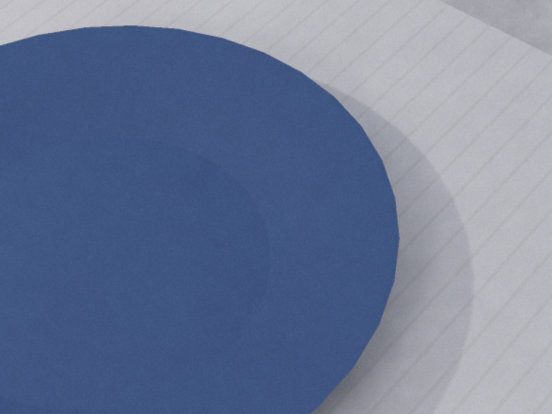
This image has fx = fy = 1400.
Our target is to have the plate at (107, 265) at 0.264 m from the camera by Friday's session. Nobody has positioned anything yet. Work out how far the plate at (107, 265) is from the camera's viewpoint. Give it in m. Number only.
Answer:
0.595
